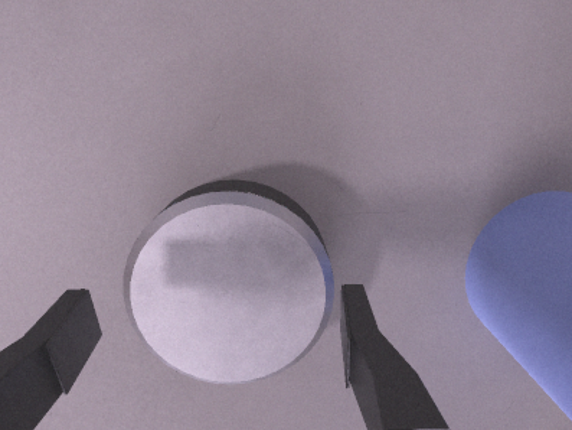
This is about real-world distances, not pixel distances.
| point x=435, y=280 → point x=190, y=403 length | 140 millimetres |
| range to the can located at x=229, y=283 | 179 millimetres |
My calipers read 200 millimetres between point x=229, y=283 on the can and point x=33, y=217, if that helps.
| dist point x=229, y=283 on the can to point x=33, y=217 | 200 millimetres |
